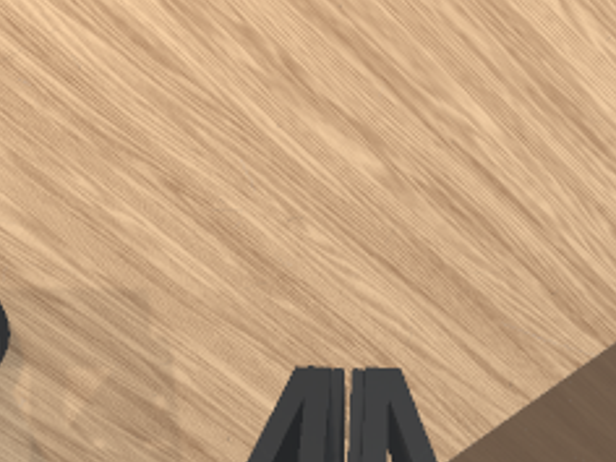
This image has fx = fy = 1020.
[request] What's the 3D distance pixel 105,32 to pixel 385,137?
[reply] Approximately 14.8 cm
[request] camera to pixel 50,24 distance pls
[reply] Approximately 50.4 cm
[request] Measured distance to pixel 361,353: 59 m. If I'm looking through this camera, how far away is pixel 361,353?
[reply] That 59 m doesn't fit this picture. I'd estimate 59.2 cm.
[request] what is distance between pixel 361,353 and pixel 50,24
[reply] Approximately 24.9 cm
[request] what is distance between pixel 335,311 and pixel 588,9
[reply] Approximately 21.7 cm
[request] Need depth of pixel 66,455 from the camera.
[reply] Approximately 64.6 cm
